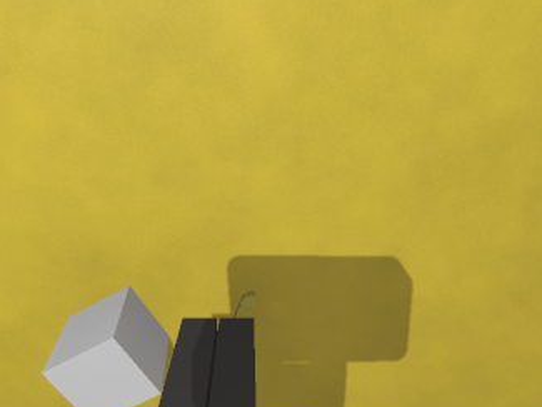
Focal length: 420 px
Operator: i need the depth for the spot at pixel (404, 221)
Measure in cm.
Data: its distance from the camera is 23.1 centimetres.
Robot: That's 23.1 cm.
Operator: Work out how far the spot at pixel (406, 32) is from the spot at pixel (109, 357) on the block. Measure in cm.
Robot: 20 cm
